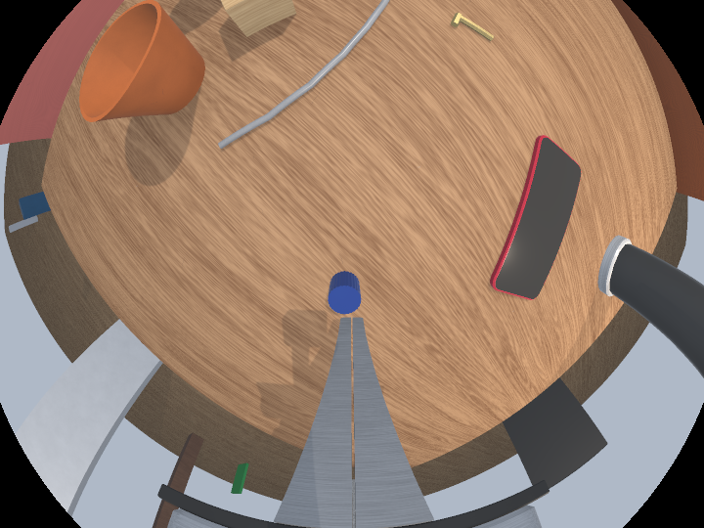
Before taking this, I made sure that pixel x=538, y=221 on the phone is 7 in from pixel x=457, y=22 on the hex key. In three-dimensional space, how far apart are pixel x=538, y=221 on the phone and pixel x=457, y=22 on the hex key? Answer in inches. 7 in.
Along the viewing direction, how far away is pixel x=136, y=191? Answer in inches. About 6 in.
